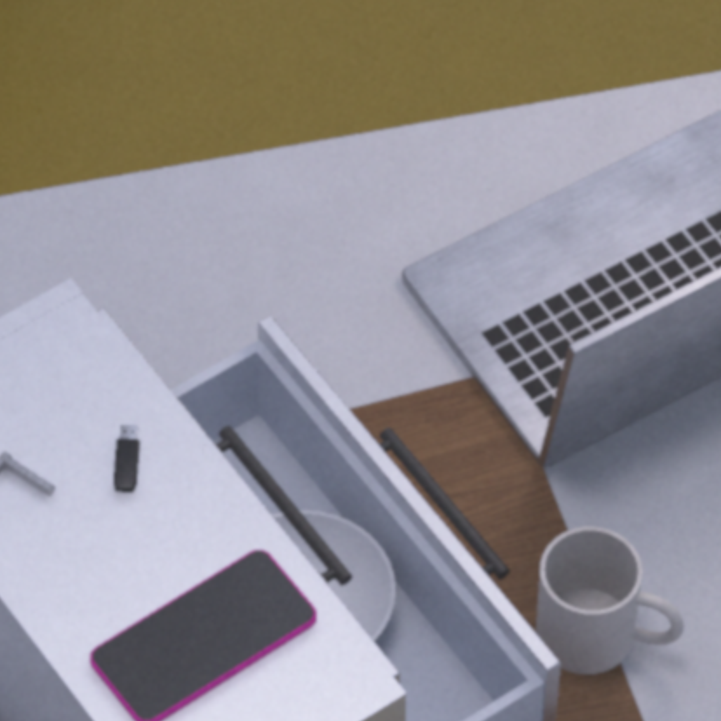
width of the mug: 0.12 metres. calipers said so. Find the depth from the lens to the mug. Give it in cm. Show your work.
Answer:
Actual size ≈ 12.0 cm, as given
Edges: (543, 640), (641, 571)
Size in the image = √((641 − 543)² + (640 − 571)²) = 120 px
Focal length ≈ 4120 px
Distance = focal length × actual size / size in the image = 4120 × 12.0 / 120 = 412.0 cm
